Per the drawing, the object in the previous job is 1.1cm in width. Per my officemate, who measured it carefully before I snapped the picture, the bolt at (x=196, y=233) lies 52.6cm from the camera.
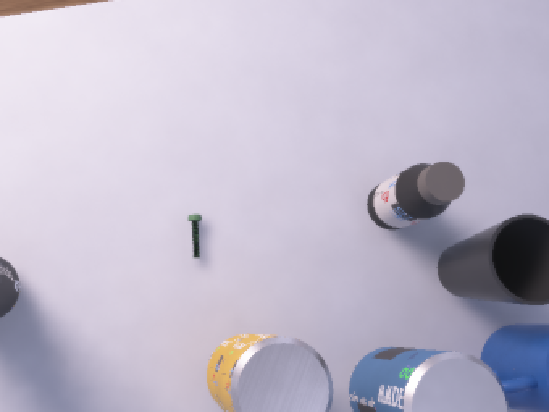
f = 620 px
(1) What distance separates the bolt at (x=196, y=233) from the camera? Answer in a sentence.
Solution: Along the camera's viewing axis, the bolt at (x=196, y=233) is 52.6cm out.
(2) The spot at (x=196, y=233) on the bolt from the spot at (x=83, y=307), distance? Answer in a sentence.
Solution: The vector from the spot at (x=196, y=233) on the bolt to the spot at (x=83, y=307) has a length of 11.3cm.
